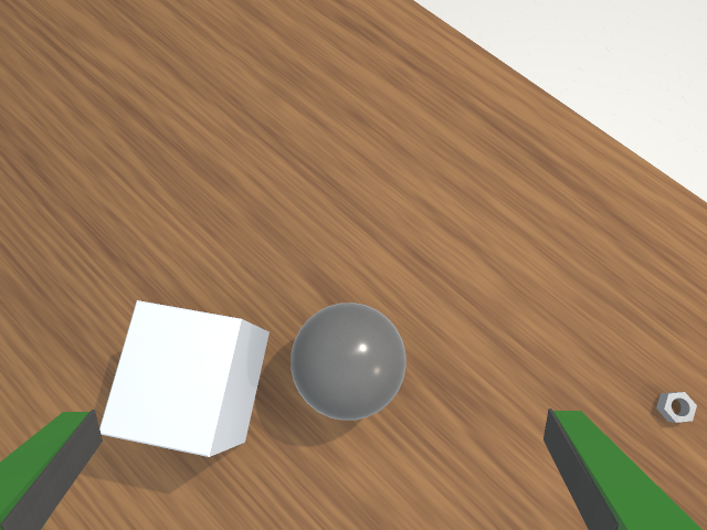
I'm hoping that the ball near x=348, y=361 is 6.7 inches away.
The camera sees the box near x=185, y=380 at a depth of 9.4 inches.
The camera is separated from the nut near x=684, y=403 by 11 inches.
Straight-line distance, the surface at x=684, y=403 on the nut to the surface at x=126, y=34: 18.1 inches.
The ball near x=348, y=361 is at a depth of 9.3 inches.
